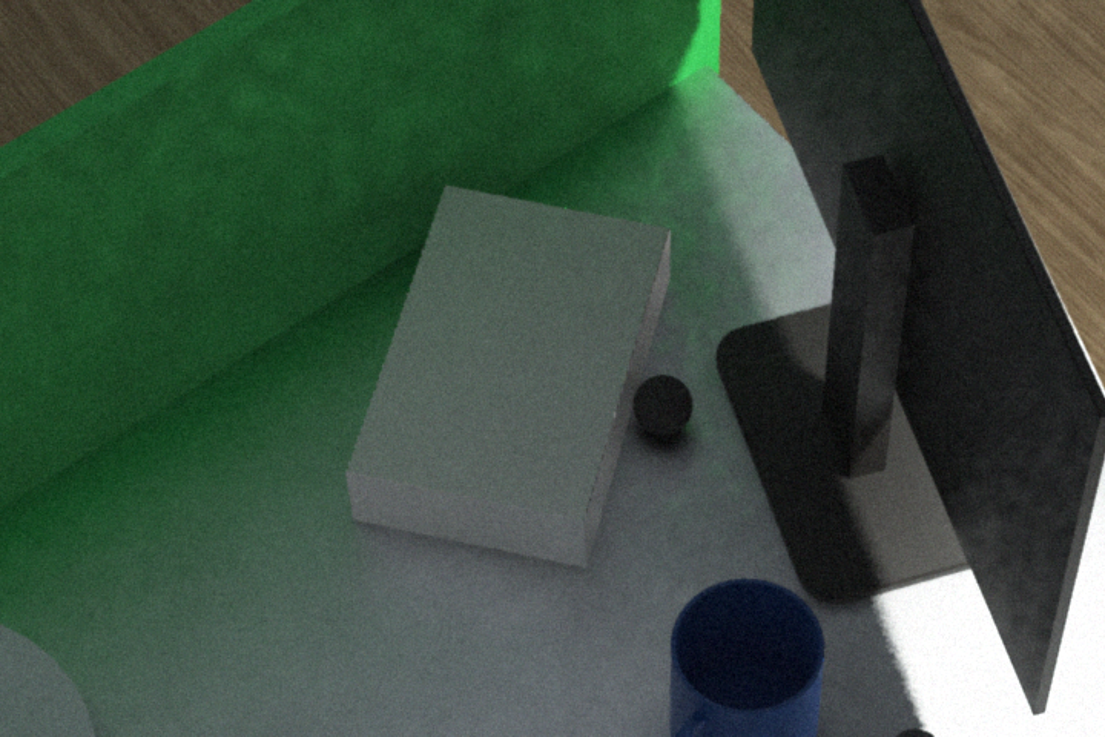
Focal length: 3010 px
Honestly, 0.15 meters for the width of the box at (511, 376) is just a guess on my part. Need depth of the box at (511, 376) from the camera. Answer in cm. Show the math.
Real size ≈ 16.3 cm
Edges: (392, 339), (631, 408)
Size in the image = √((631 − 392)² + (408 − 339)²) = 249 px
Distance = focal length × real size ÷ size in the image = 3010 × 16.3 ÷ 249 = 197.0 cm
